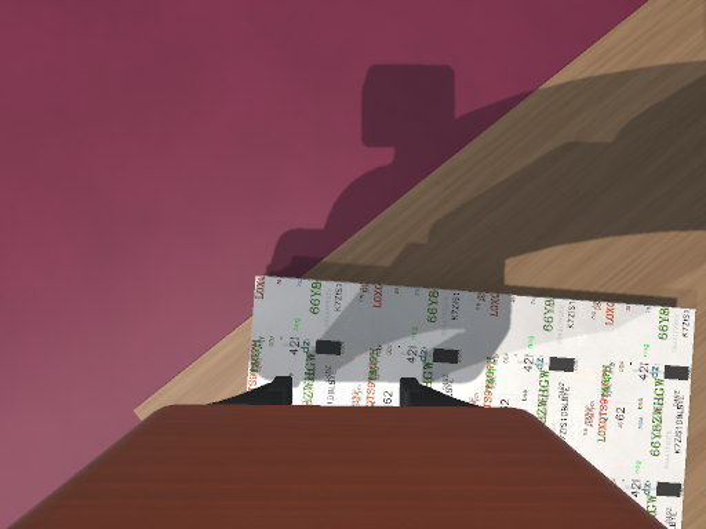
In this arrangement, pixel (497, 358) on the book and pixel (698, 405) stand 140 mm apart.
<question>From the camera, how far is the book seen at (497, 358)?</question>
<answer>185 mm.</answer>
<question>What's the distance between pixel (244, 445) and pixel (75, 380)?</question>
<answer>195 mm.</answer>
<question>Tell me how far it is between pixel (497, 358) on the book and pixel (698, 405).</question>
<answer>140 mm.</answer>
